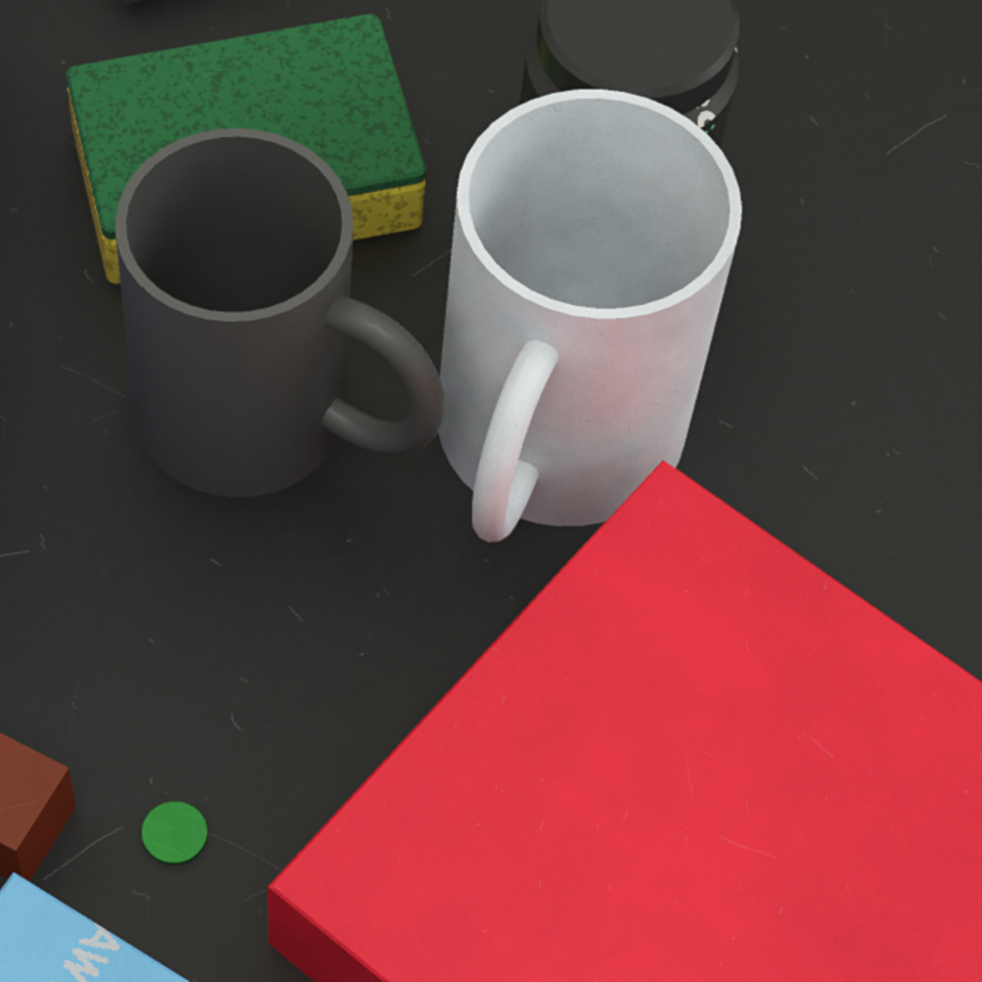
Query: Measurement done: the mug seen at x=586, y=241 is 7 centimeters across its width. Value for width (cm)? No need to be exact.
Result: 7
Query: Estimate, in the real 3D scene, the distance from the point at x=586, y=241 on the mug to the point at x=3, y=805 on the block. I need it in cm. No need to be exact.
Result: 23
